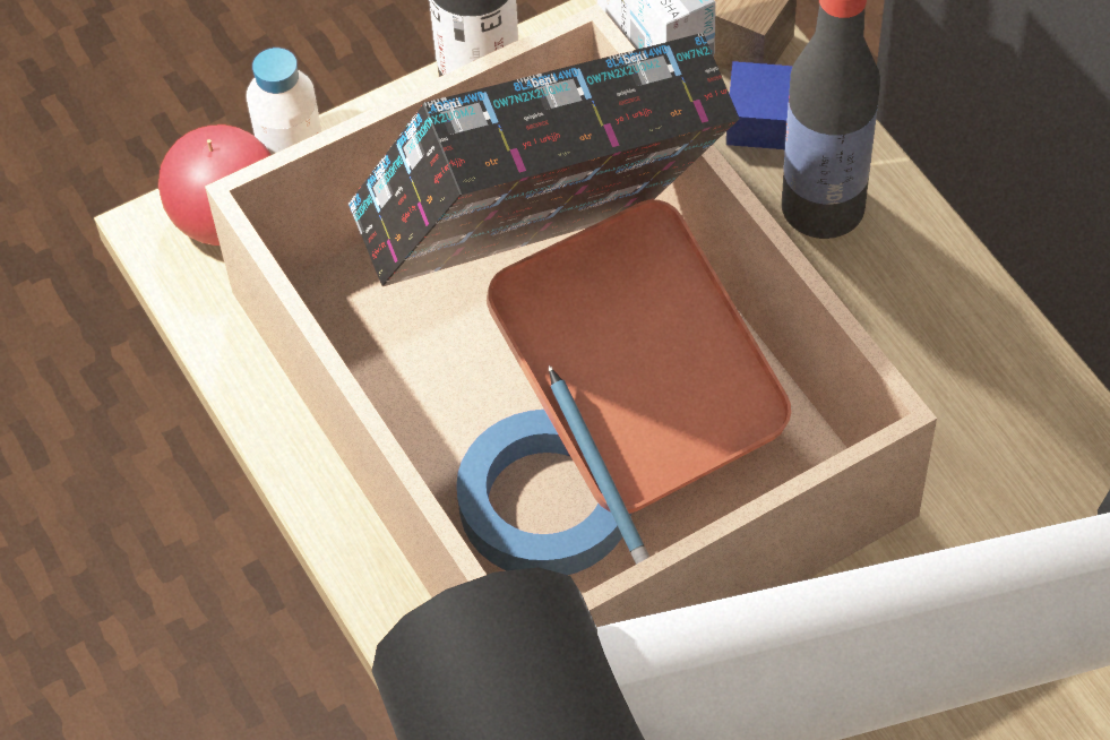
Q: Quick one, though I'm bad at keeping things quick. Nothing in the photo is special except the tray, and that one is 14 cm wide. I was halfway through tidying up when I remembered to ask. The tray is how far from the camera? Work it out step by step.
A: Actual size = 14.0 cm (as stated)
Opposite edges: (543, 407), (731, 301)
Apparent size = sqrt((731 - 543)**2 + (407 - 301)**2) = 216 px
Focal length ~ 2410 px
Distance from the camera = focal length * actual size / apparent size = 2410 * 14.0 / 216 = 156.2 cm
